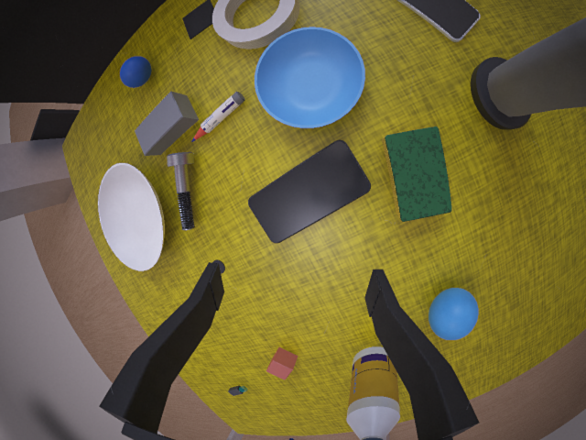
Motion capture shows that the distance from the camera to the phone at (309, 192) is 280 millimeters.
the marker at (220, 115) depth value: 277 millimeters.
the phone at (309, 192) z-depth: 280 millimeters.
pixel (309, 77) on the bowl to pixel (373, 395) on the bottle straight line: 384 millimeters.
